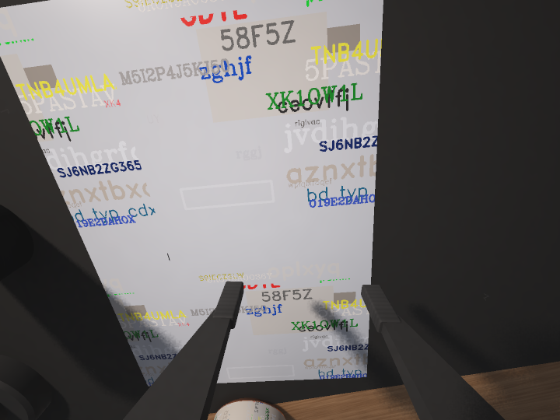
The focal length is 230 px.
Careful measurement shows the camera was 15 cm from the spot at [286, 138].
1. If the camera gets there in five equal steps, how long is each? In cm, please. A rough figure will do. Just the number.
3
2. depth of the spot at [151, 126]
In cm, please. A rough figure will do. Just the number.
15
